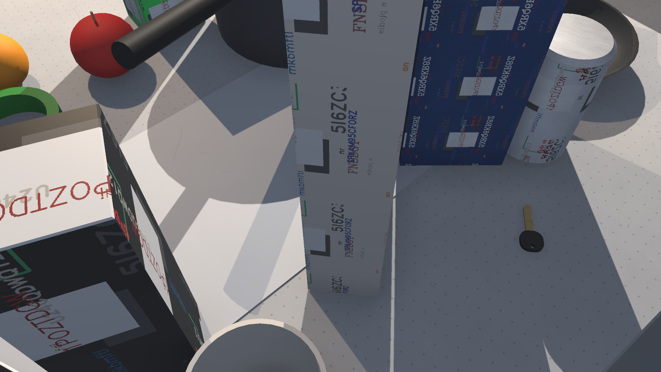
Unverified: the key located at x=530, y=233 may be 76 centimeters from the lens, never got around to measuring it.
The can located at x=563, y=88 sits 41 centimeters from the camera.
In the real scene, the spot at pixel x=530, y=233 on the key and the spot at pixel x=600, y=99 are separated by 20 centimeters, point to point.
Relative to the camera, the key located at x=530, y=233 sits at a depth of 44 centimeters.
